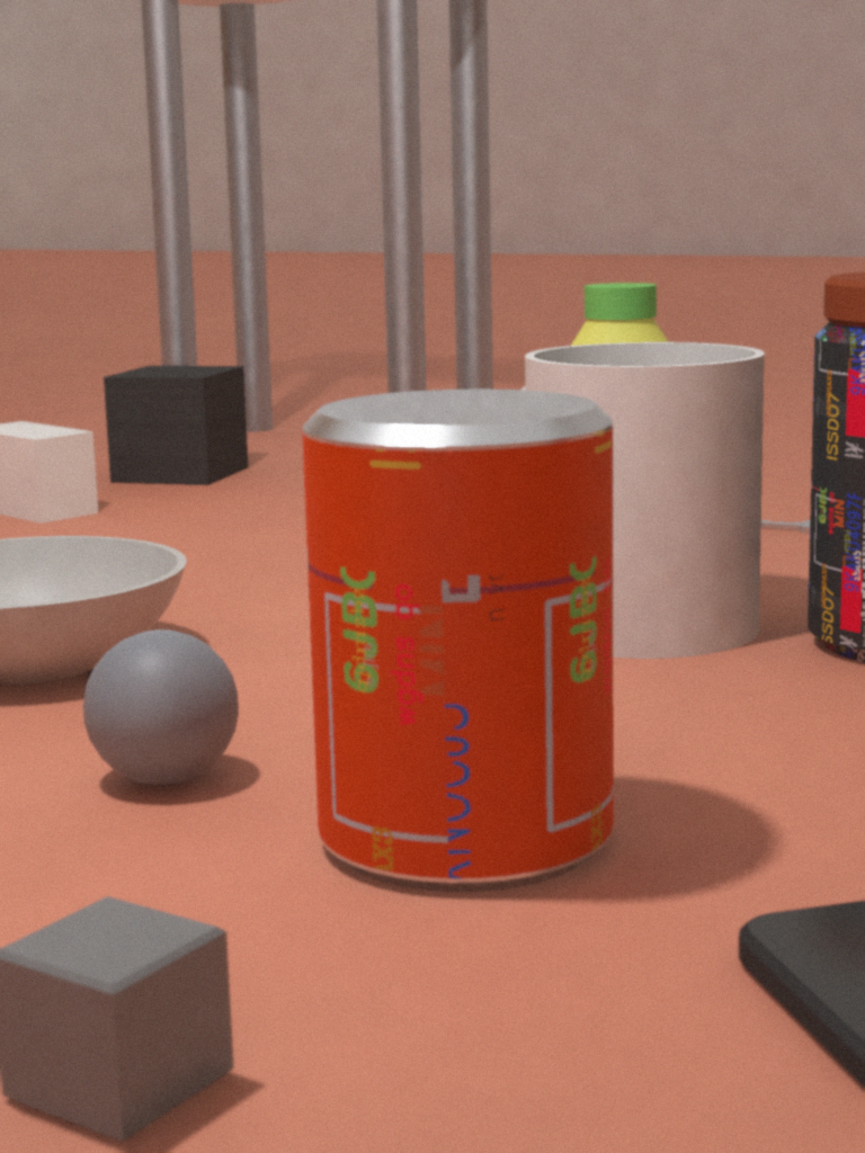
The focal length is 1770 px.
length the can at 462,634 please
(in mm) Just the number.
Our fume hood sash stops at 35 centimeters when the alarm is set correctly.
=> 123
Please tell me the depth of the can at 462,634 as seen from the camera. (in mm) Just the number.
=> 397
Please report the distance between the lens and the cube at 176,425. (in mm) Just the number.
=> 968
